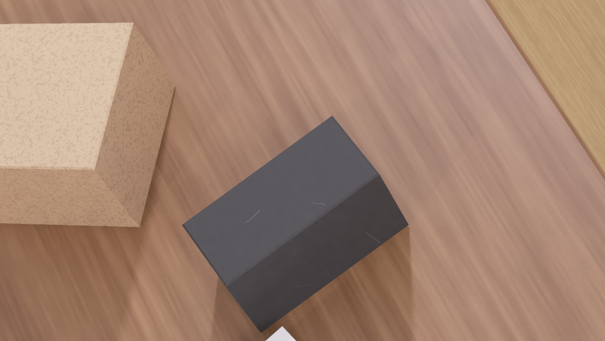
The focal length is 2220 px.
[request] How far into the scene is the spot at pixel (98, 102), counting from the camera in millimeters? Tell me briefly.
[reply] Looks like 922mm.
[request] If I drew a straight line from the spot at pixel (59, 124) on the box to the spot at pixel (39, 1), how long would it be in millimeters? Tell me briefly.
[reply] That's roughly 123mm.
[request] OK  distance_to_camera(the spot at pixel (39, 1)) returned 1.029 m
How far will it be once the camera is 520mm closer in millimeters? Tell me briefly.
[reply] That would be 509mm.
